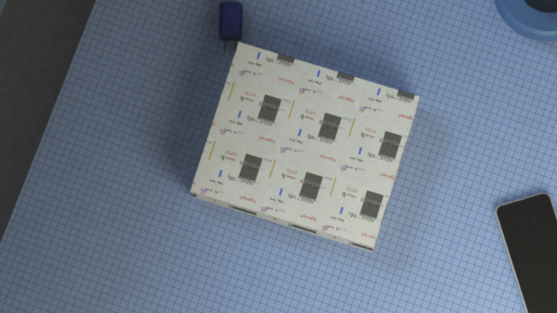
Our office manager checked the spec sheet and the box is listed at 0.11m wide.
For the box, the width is 0.11m.
